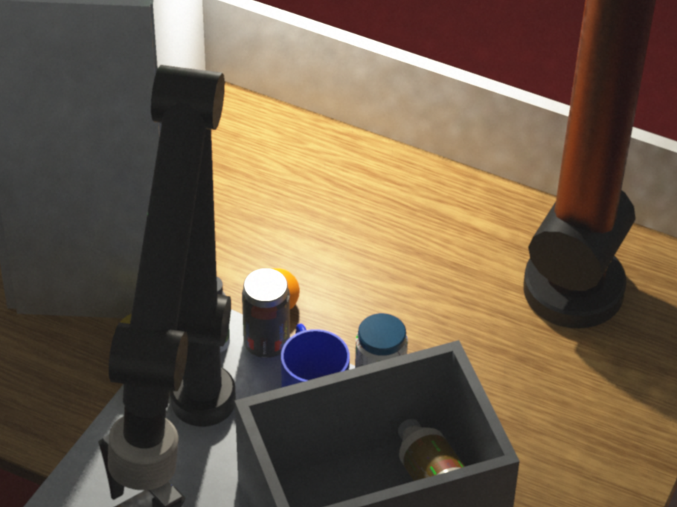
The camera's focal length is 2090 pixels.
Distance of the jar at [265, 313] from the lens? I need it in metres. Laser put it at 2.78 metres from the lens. 2.78
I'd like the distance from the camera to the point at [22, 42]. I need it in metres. 2.52
